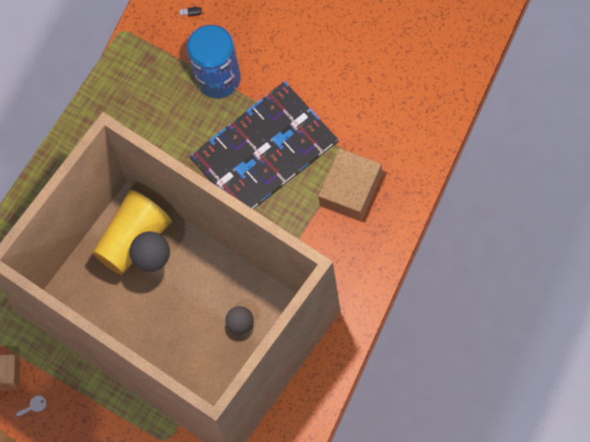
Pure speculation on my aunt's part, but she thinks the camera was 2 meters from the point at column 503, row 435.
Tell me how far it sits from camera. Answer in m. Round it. It's roughly 3.9 meters from the lens.
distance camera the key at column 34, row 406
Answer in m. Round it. It's roughly 3.1 meters from the lens.
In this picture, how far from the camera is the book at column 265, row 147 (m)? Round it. I'd say 3.2 meters.
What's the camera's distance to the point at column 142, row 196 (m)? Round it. 3.1 meters, roughly.
